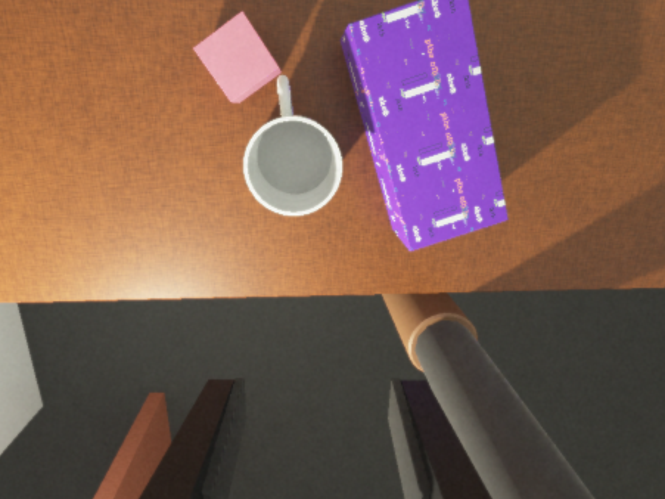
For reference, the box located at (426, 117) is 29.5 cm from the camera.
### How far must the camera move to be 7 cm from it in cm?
22.5 cm

